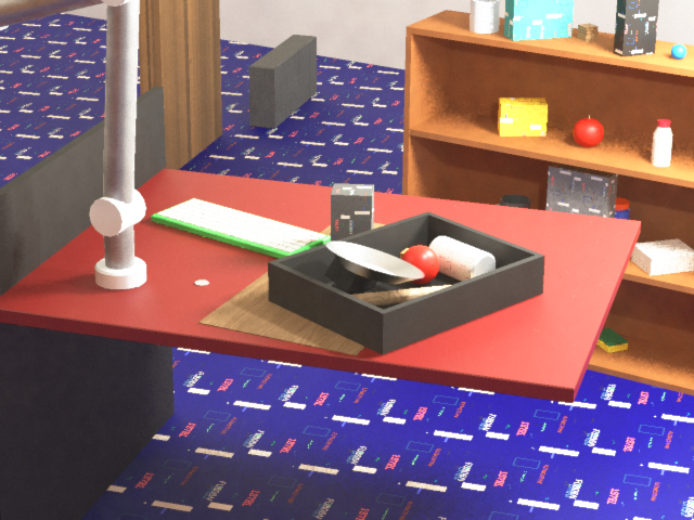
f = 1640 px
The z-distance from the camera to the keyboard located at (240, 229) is 3.24 metres.
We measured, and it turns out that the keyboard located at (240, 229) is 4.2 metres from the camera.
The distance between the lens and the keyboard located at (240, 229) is 4.2 metres.
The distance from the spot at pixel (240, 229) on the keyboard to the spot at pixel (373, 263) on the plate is 0.51 metres.
